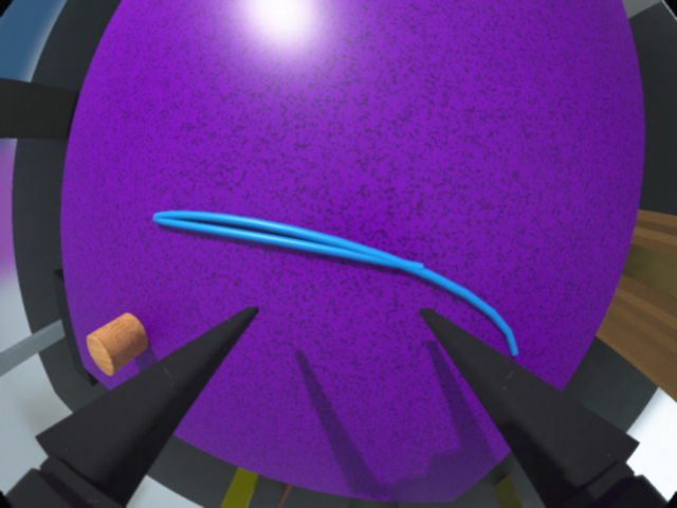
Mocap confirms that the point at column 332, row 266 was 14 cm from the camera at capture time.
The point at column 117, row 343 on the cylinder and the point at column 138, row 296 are 4.3 cm apart.
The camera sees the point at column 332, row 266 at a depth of 14 cm.
